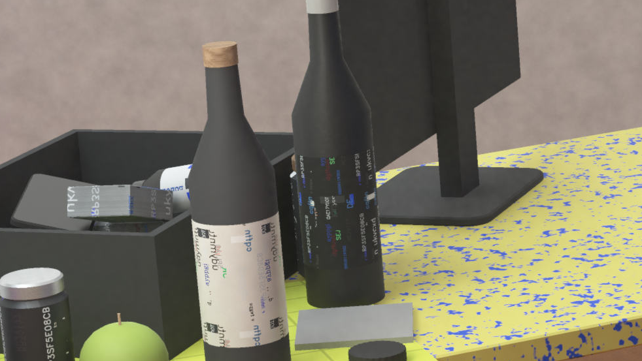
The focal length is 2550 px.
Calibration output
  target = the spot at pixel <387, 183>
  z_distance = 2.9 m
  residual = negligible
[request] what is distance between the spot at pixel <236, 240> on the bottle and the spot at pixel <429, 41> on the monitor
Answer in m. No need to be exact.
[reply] approximately 0.6 m
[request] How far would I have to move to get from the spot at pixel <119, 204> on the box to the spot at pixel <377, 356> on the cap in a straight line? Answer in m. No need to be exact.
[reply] approximately 0.3 m
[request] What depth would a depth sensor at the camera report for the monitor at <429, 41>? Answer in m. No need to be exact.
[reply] approximately 2.8 m
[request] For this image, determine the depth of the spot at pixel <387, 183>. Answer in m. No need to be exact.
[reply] 2.9 m
